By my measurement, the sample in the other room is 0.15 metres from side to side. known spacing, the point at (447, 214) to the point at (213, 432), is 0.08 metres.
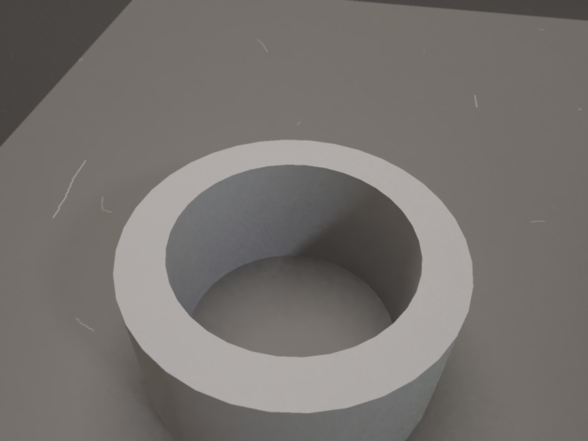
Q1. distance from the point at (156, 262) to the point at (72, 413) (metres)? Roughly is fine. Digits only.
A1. 0.05

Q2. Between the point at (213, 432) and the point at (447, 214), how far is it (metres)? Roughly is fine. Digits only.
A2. 0.08

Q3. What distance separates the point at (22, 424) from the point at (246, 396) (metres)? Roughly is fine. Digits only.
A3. 0.07

